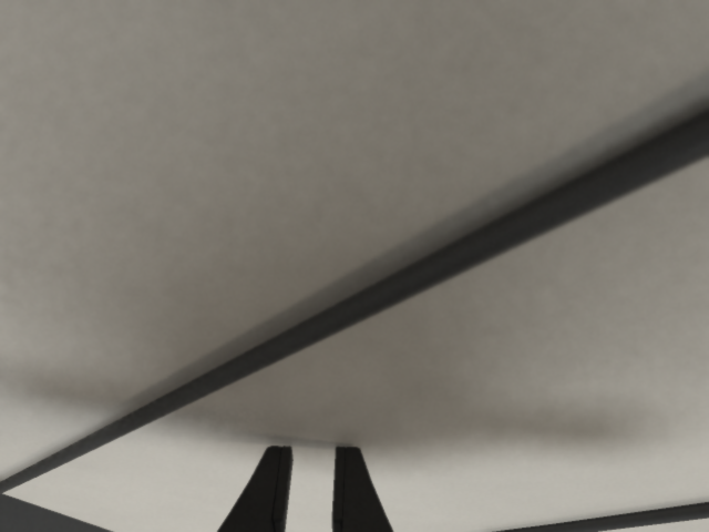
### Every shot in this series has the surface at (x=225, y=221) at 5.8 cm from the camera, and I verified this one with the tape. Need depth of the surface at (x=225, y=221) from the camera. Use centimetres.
5.8 cm, as you mentioned.

